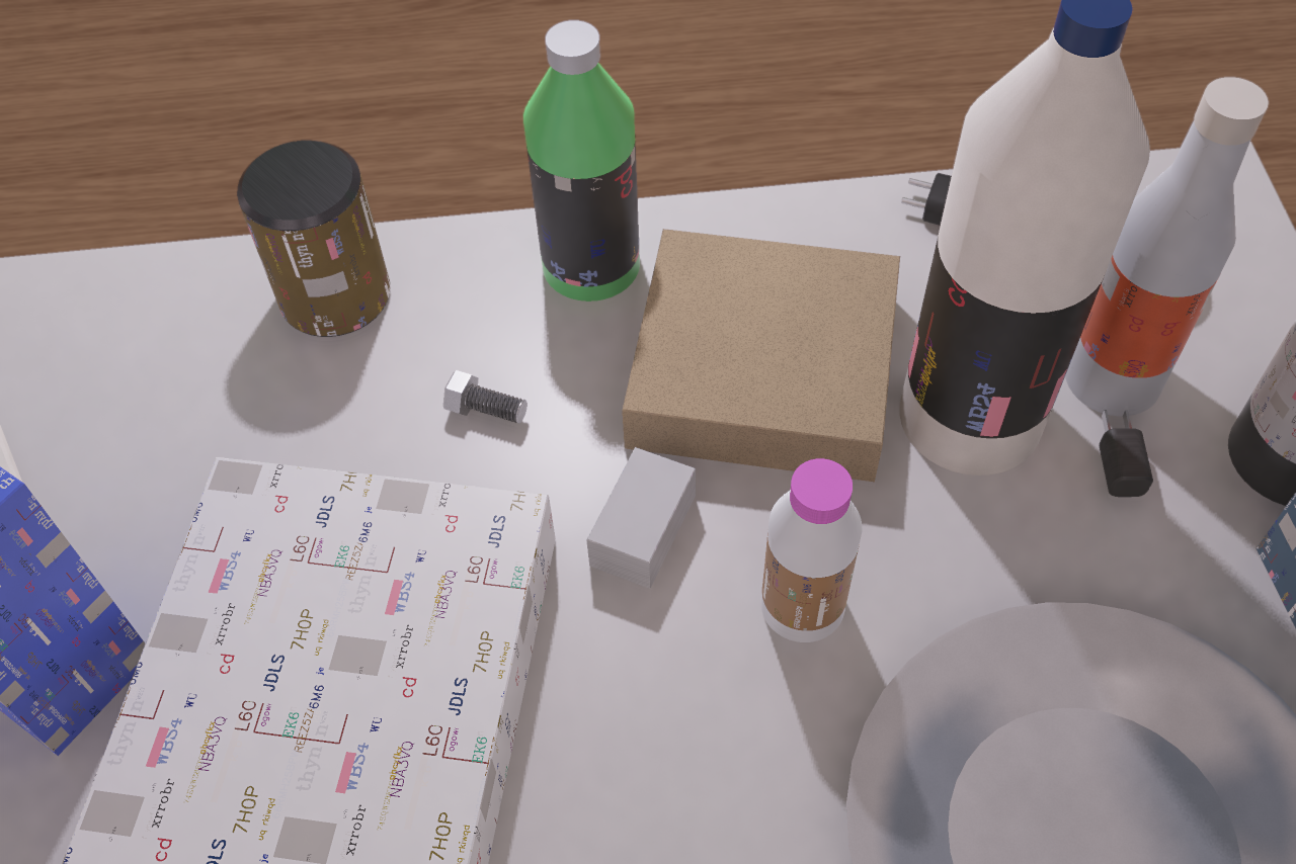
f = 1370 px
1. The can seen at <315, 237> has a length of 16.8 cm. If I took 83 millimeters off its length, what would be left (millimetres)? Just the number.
85
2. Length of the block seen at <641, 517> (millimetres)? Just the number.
99
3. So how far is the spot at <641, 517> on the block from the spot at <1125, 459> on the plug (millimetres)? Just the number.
385
